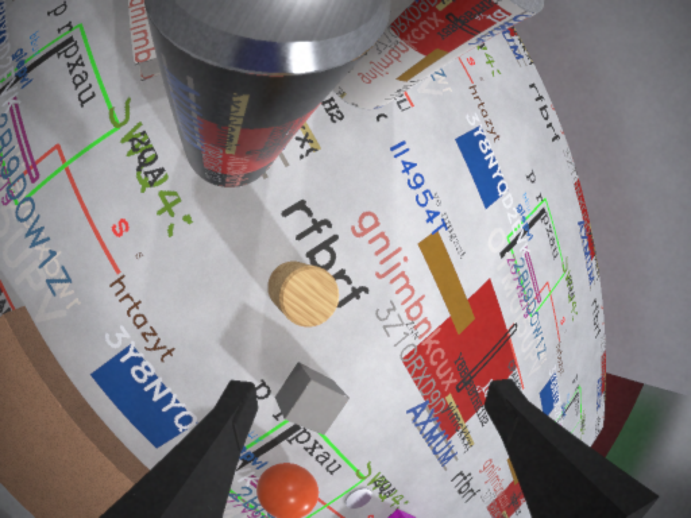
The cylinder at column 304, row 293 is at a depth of 14.7 cm.
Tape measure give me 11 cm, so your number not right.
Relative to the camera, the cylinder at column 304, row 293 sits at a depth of 11 cm.
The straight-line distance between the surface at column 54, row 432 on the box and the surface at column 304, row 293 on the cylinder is 12.8 cm.
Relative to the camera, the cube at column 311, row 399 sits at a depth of 12.1 cm.
